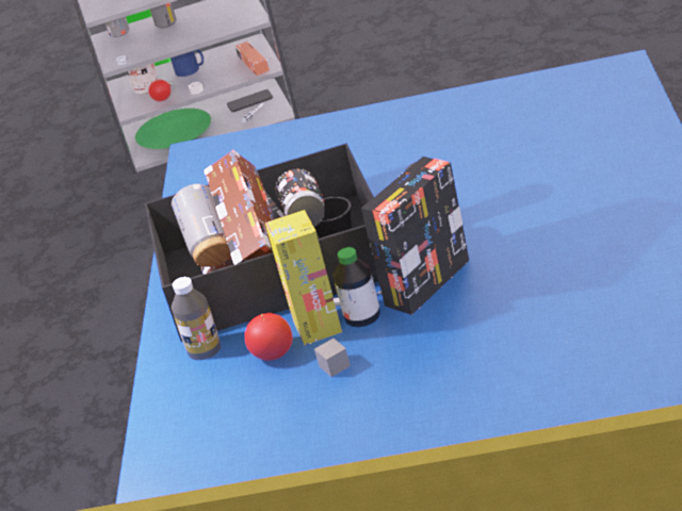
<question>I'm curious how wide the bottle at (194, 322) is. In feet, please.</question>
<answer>roughly 0.2 feet</answer>
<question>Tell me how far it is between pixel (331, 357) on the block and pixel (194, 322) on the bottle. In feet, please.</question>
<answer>roughly 0.8 feet</answer>
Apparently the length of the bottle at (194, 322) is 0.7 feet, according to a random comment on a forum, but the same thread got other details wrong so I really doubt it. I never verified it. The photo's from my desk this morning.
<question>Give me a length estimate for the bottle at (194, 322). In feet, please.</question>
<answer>roughly 0.5 feet</answer>
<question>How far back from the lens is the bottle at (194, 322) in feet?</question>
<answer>roughly 7.5 feet</answer>
